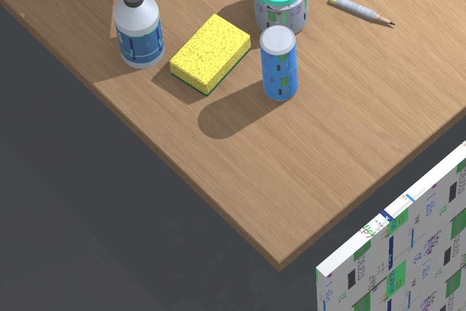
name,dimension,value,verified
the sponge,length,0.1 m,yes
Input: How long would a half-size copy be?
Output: 0.05 m.
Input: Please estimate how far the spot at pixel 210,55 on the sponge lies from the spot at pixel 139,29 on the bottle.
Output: 0.1 m.
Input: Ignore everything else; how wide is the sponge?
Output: 0.07 m.
